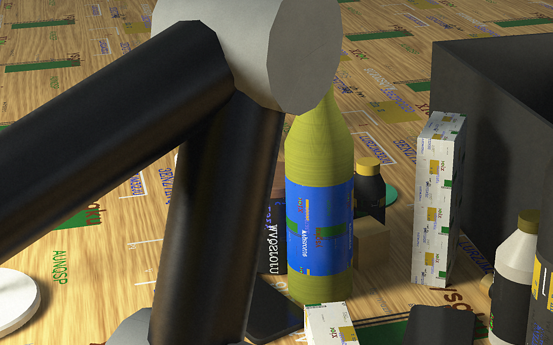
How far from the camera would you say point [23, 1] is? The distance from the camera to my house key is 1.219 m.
2.475 m
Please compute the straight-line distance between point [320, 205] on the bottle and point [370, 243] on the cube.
0.141 m
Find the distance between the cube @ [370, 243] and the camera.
1.025 m
